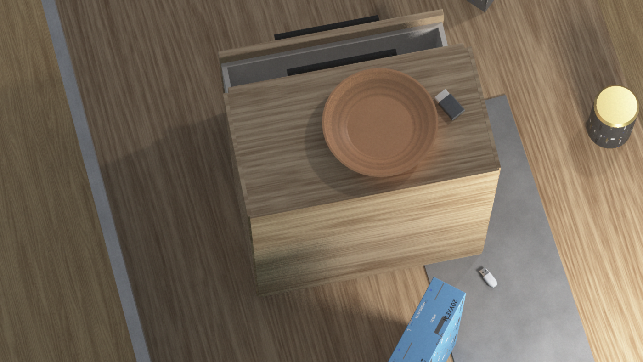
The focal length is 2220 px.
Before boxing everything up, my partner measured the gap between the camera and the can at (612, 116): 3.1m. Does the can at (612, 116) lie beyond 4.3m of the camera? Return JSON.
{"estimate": false}
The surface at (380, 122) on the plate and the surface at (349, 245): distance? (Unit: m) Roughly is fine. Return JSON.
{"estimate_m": 0.2}
